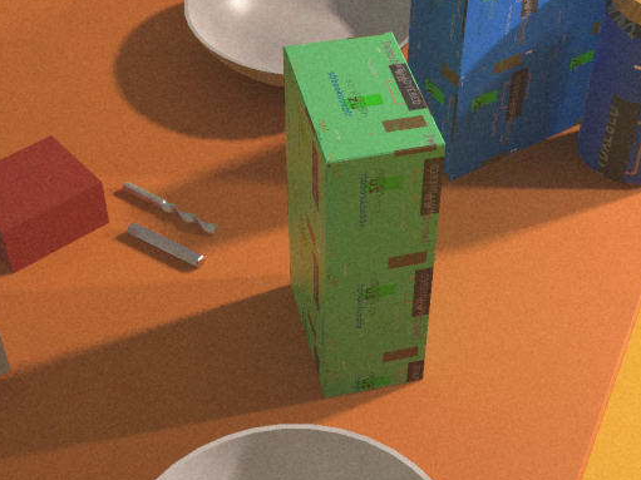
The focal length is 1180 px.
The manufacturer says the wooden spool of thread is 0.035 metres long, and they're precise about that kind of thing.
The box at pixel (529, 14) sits 0.75 metres from the camera.
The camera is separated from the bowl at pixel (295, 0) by 0.96 metres.
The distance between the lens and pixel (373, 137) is 0.57 metres.
